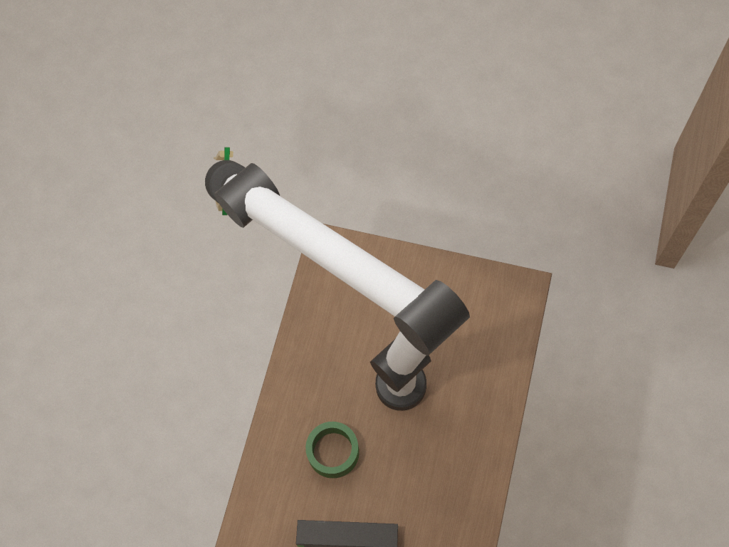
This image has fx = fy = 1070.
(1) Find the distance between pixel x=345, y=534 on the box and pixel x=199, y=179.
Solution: 4.7ft.
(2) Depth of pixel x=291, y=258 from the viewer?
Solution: 9.9ft.
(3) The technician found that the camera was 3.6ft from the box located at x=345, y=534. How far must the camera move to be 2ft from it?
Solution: 1.6ft.
